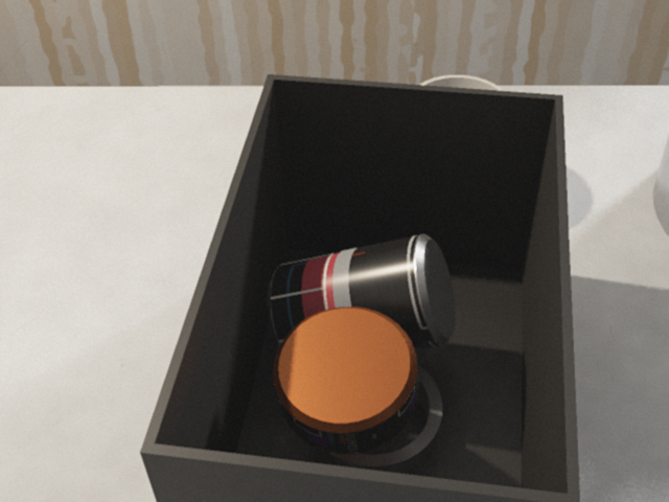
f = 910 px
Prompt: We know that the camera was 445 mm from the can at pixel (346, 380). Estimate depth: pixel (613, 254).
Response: That's 625 mm.

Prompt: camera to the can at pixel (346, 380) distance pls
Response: 445 mm.

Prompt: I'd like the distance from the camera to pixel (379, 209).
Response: It's 592 mm away.

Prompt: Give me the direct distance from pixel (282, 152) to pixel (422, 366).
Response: It comes to 159 mm.

